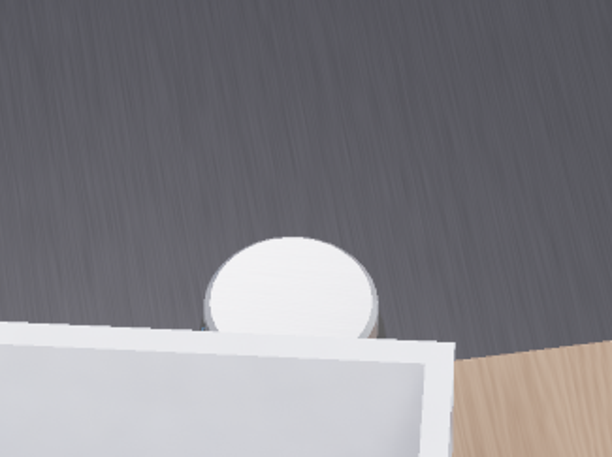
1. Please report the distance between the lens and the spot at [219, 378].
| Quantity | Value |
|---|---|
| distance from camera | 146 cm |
146 cm.
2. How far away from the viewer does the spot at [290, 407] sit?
147 cm.
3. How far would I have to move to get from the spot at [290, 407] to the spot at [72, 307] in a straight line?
103 cm.
